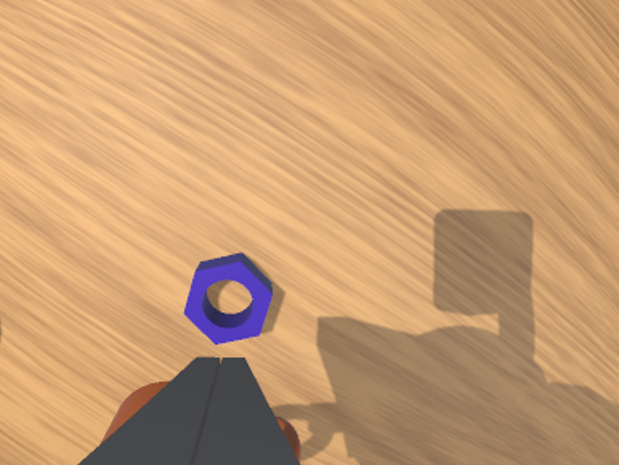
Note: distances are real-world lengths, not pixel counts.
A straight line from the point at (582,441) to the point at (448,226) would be 8.8 inches long.
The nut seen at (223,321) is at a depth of 8.5 inches.
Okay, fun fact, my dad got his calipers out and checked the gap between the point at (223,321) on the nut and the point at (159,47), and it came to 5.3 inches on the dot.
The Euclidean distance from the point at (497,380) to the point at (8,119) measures 12.2 inches.
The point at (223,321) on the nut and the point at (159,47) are 5.3 inches apart.
